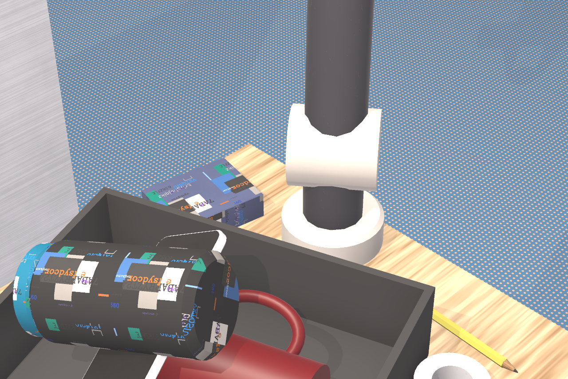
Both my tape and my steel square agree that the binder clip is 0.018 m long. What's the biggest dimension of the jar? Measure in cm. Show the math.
Distance from the camera ≈ 82.0 cm
Endpoints: (13, 291), (238, 307)
Size in the image = √((238 - 13)² + (307 - 291)²) = 226 px
Focal length ≈ 1130 px
Physical size = distance from the camera · size in the image / focal length = 82.0 · 226 / 1130 = 16.4 cm
